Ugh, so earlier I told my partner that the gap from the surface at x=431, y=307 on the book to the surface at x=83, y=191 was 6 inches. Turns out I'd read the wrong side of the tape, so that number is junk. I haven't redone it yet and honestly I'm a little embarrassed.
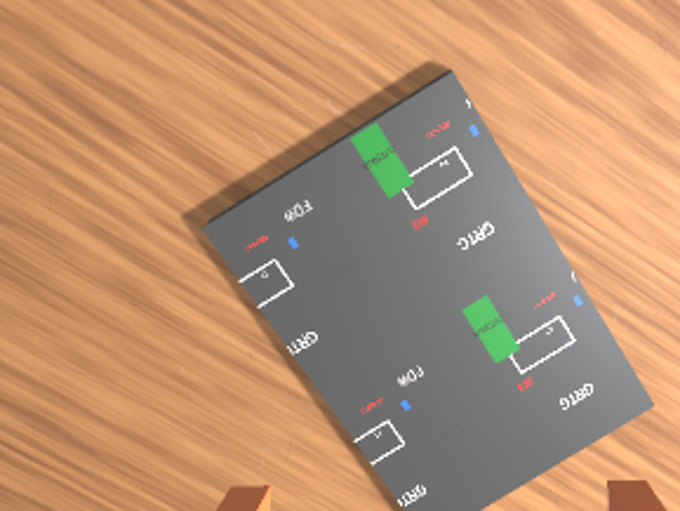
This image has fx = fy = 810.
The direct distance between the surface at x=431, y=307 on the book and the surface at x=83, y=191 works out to 7 inches.
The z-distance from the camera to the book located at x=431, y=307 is 15 inches.
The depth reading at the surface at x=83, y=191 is 15 inches.
